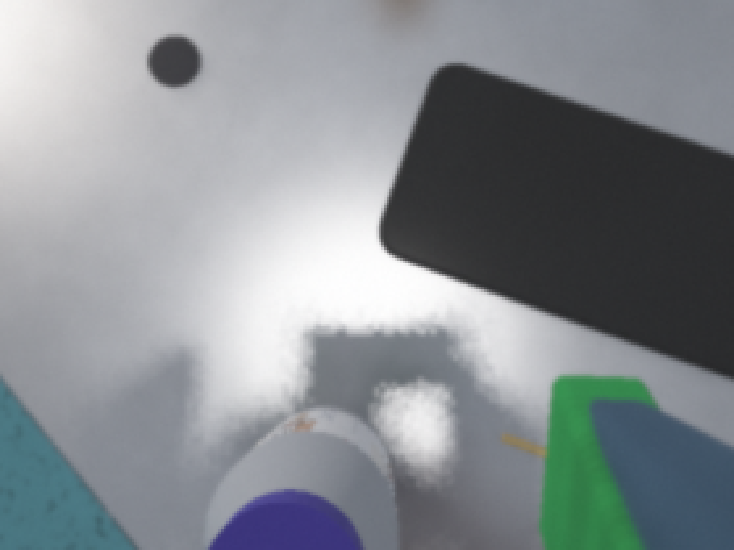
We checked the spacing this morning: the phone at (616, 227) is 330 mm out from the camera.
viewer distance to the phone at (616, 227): 330 mm
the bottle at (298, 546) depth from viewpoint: 178 mm
